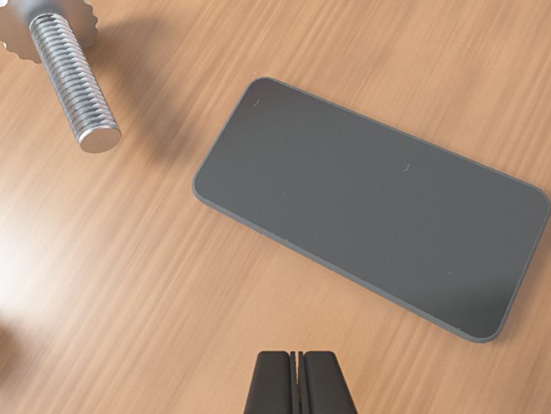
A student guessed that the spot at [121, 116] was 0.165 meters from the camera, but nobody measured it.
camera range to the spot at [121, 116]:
0.216 meters
